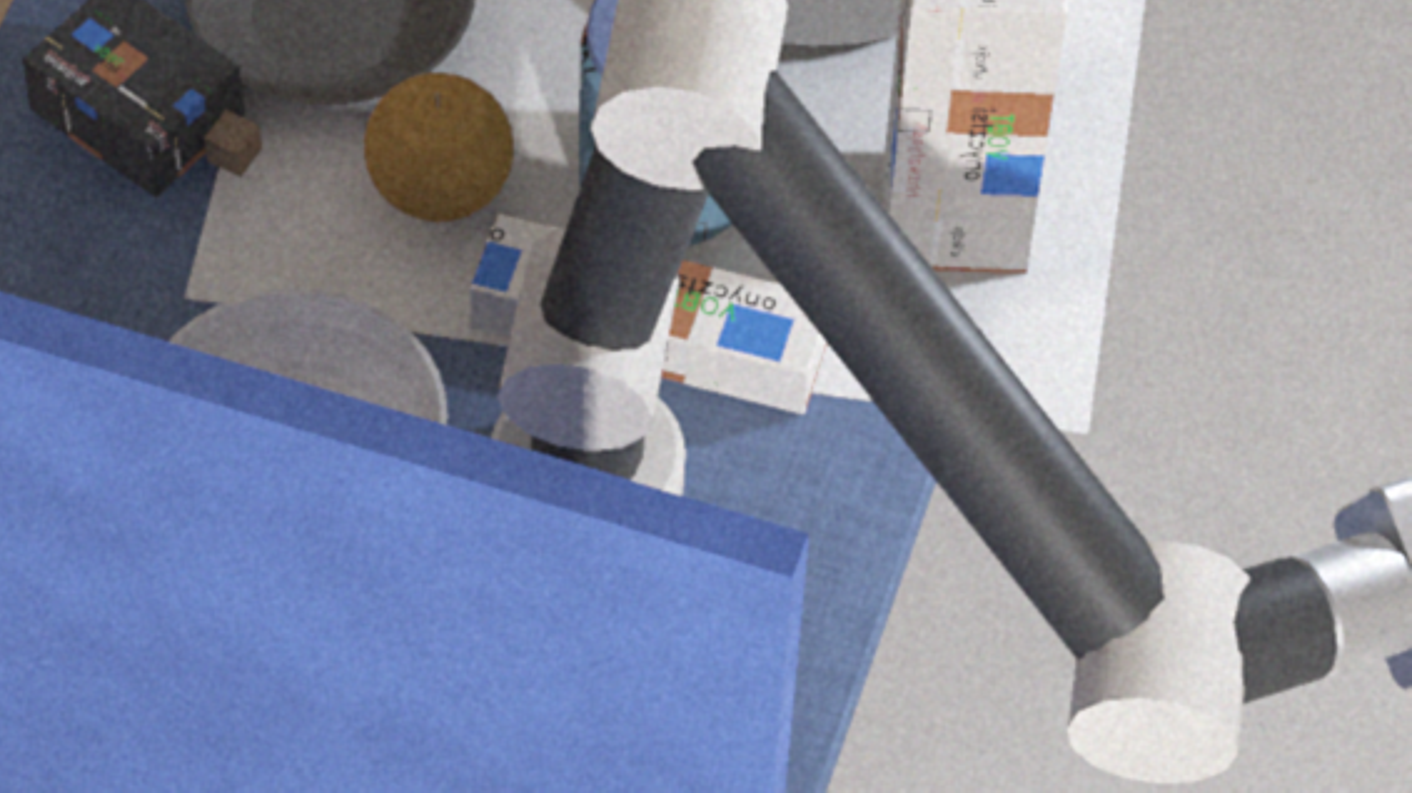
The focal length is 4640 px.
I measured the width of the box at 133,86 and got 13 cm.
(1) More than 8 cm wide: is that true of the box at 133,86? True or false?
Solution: true
